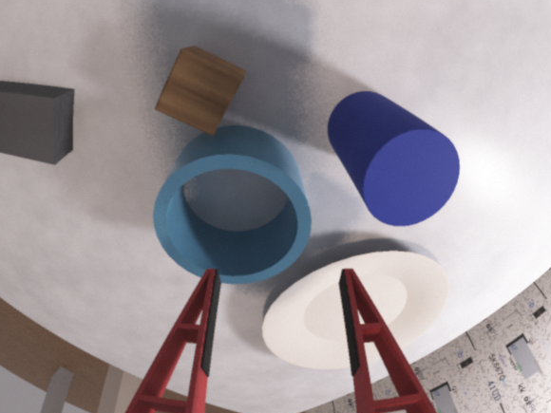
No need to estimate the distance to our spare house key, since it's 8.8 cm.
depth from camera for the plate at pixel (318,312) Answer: 29 cm
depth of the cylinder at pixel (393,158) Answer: 12 cm
